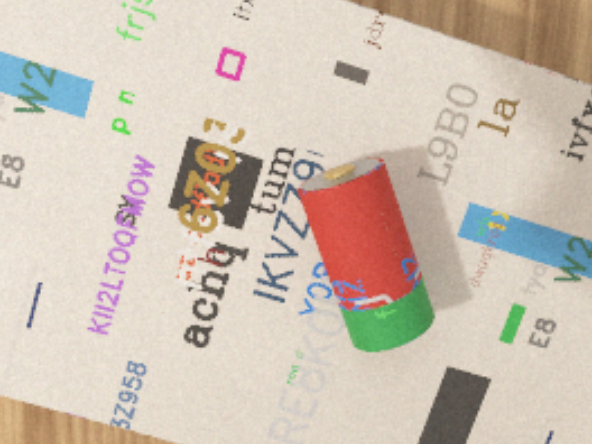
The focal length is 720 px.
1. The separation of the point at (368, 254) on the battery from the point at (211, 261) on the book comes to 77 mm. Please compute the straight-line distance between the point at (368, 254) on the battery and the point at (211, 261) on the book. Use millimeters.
I get 77 mm.
